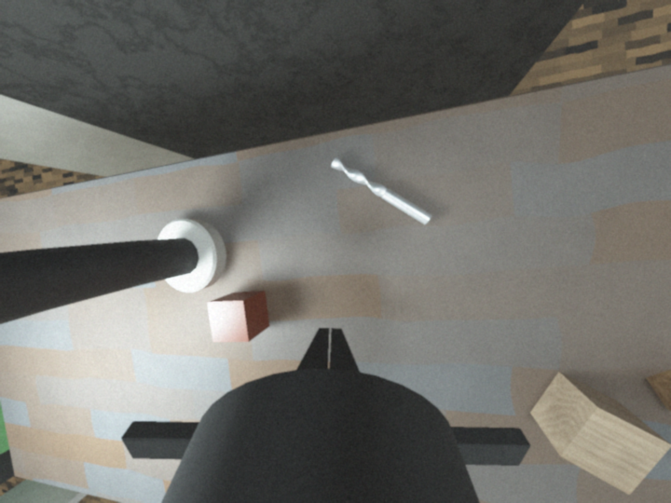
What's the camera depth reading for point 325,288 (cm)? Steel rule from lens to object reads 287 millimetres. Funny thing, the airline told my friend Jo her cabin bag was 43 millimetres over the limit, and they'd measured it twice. You said it's 28.7 centimeters.
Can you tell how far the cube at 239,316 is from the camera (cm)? The camera is 26.7 centimeters from the cube at 239,316.
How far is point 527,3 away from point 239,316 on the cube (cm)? 62.3 centimeters
